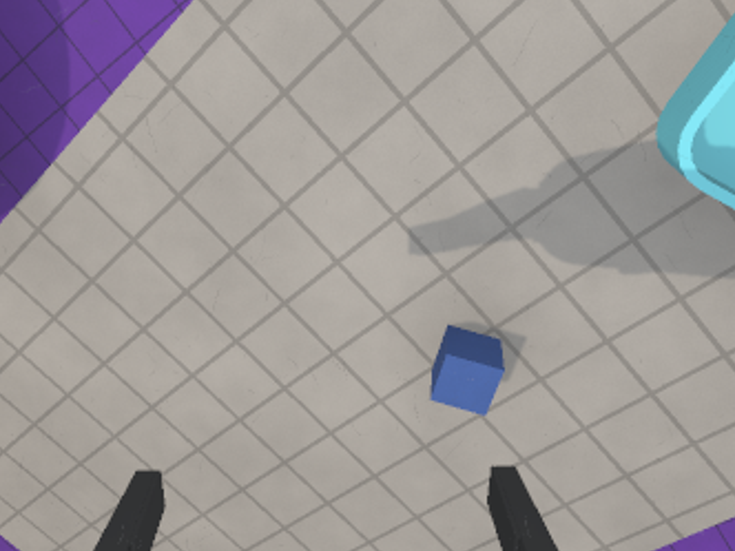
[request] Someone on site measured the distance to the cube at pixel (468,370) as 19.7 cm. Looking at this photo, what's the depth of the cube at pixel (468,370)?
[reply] 19.7 cm
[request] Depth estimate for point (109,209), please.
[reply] 21 cm
